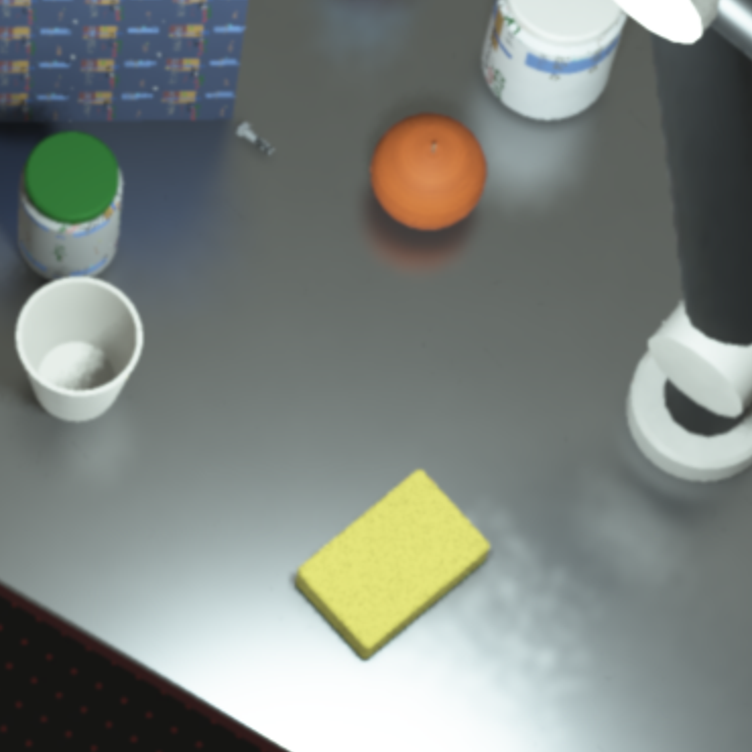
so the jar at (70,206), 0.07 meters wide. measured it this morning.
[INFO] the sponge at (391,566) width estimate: 0.08 meters.
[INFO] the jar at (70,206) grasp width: 0.07 meters.
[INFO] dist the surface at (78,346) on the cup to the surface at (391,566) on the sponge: 0.28 meters.
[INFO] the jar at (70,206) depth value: 3.7 meters.
